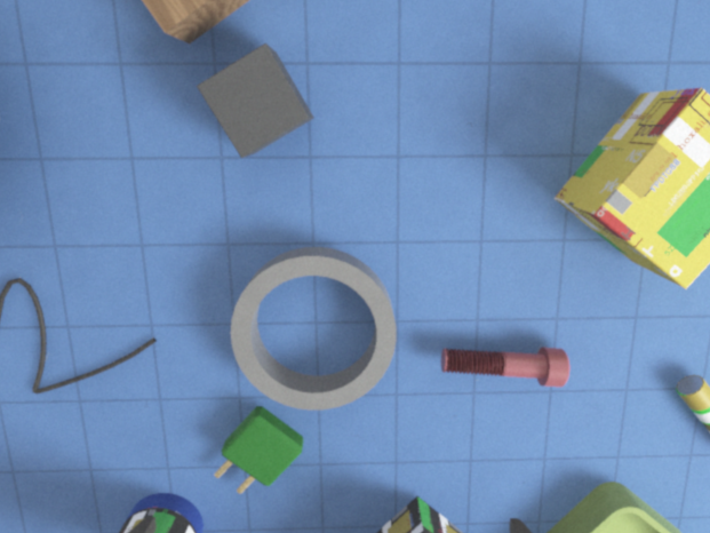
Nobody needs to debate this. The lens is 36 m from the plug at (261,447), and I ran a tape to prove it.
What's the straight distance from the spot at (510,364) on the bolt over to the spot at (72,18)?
32.3 centimeters.
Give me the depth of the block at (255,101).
27.9 centimeters.
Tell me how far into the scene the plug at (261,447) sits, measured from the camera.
That 36 m doesn't fit this picture. I'd estimate 35.7 centimeters.
